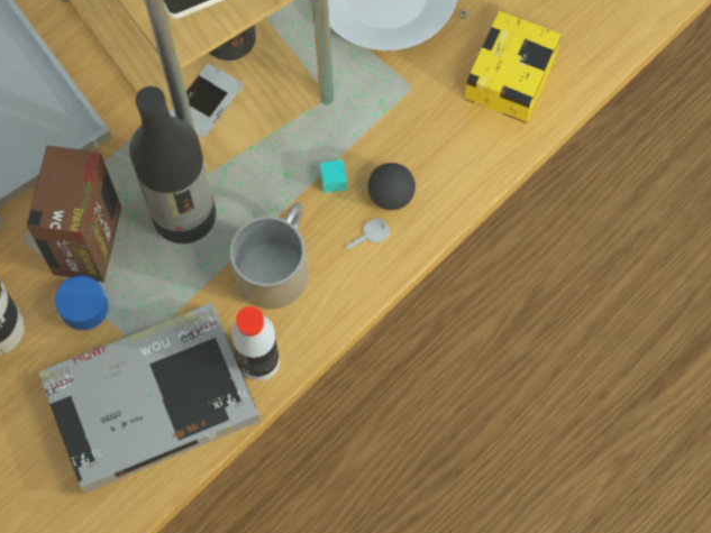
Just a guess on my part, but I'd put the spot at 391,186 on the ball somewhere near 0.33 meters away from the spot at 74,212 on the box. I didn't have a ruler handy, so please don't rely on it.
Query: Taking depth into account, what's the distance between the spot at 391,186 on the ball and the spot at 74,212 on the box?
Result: around 0.36 meters
